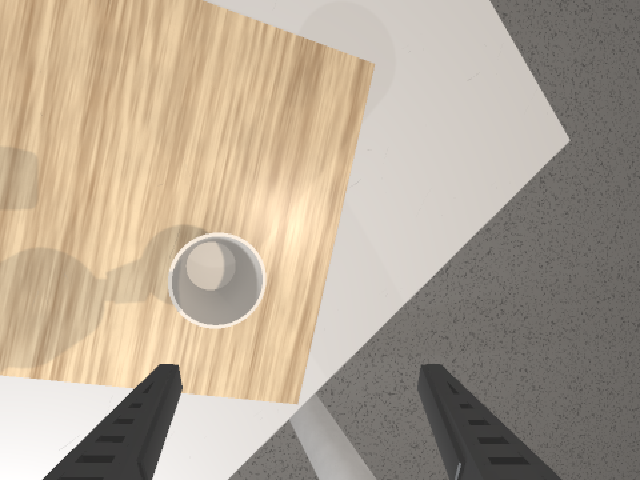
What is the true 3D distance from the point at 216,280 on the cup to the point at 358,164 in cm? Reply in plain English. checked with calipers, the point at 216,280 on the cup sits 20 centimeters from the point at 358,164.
Using the given value, 20 centimetres.
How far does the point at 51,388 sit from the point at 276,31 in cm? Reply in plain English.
I get 41.7 centimetres.
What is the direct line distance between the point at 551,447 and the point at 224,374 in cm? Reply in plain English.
Straight line: 196.8 centimetres.
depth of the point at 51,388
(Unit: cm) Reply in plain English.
36 centimetres.
